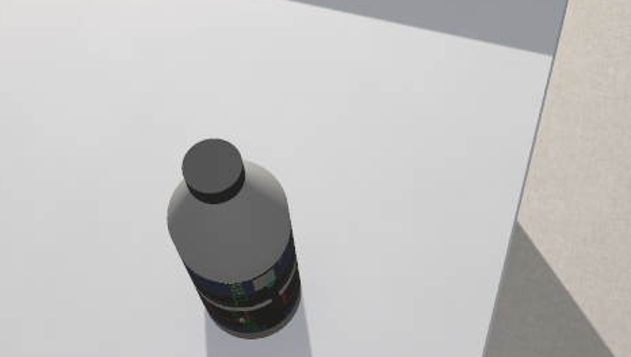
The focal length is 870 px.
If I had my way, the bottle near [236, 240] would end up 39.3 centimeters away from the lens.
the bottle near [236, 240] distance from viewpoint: 44.8 centimeters
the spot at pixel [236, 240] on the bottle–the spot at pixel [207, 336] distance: 15.6 centimeters
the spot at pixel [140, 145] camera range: 64.7 centimeters
